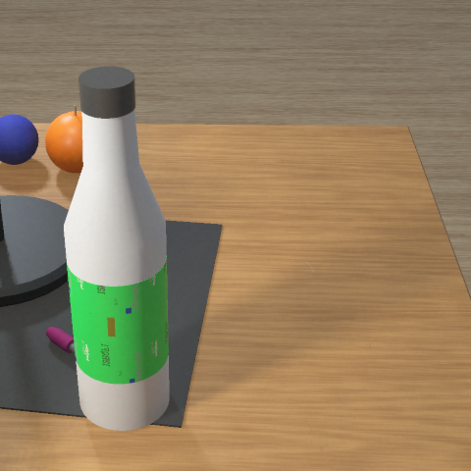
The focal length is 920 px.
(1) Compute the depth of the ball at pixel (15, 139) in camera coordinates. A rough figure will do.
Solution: 87 cm
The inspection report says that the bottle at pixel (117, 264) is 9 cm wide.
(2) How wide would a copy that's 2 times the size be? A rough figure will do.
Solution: 18 cm
